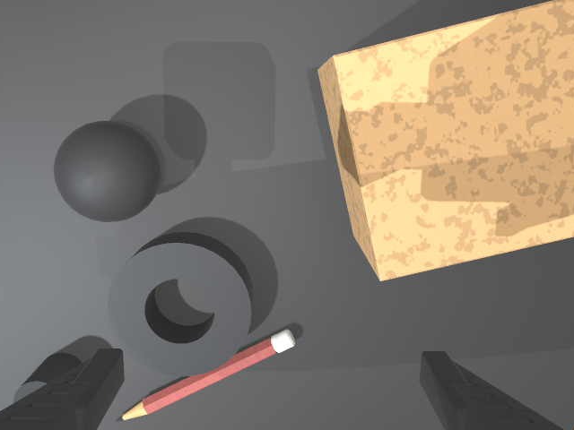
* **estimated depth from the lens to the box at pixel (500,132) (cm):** 16.2
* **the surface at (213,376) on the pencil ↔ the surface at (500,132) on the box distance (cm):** 17.2
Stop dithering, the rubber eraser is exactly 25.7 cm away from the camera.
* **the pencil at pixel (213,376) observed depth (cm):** 24.2
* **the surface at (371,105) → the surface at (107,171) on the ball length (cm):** 10.2
